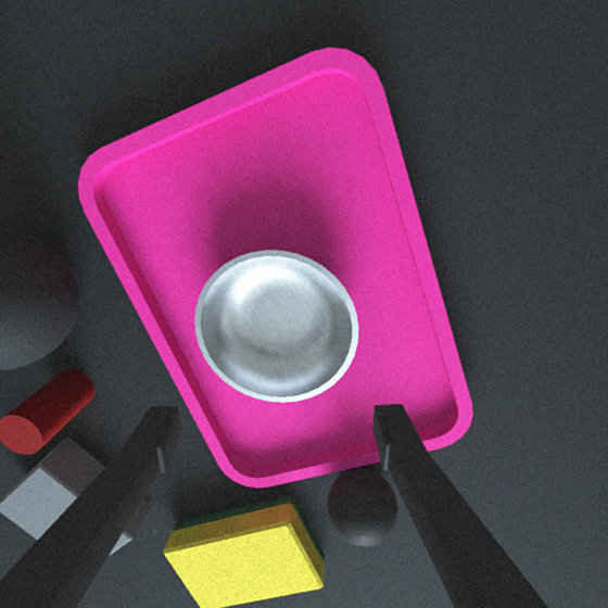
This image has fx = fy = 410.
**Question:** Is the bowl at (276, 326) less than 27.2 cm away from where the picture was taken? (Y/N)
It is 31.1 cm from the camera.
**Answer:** N.

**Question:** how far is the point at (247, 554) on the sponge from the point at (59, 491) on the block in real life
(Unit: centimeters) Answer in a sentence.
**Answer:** The 3D distance between the point at (59, 491) on the block and the point at (247, 554) on the sponge comes to 17.3 cm.

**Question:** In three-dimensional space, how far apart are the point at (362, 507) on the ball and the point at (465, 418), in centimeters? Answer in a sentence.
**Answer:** In the real scene, the point at (362, 507) on the ball and the point at (465, 418) are separated by 10.4 cm, point to point.

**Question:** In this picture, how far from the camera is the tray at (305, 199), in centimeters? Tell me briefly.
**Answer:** The depth of the tray at (305, 199) is 28.2 cm.

